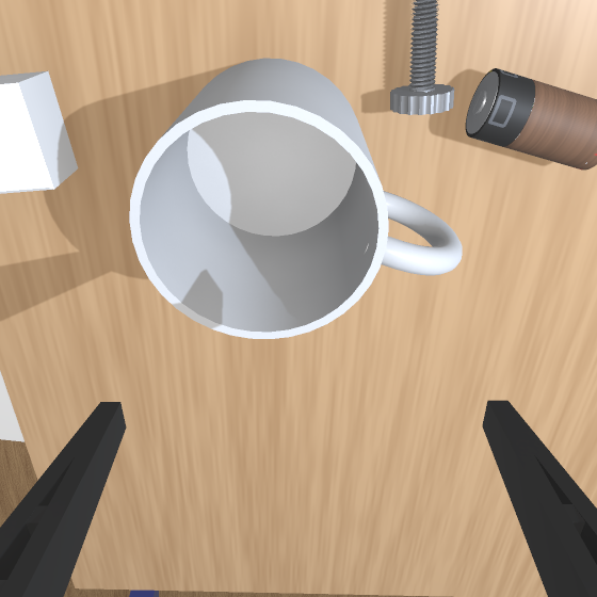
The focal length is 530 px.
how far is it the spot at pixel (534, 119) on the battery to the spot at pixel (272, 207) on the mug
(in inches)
The straight-line distance between the spot at pixel (534, 119) on the battery and the spot at pixel (272, 207) on the mug is 4.3 inches.
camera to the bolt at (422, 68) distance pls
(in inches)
The scene depth at the bolt at (422, 68) is 7.7 inches.
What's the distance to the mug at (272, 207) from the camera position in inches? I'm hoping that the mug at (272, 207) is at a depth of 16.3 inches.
The camera sees the mug at (272, 207) at a depth of 9.4 inches.
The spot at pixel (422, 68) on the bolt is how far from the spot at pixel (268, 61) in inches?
Measured in 3D, the distance from the spot at pixel (422, 68) on the bolt to the spot at pixel (268, 61) is 2.3 inches.
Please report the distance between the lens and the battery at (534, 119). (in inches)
The camera sees the battery at (534, 119) at a depth of 7.7 inches.
